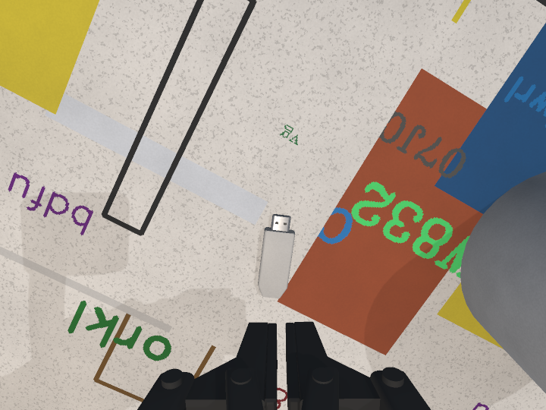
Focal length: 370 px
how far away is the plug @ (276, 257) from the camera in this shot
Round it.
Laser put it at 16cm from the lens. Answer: 16cm
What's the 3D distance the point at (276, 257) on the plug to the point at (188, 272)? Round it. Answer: 4cm
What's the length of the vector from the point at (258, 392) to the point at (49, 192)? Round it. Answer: 13cm
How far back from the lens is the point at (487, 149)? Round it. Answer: 15cm
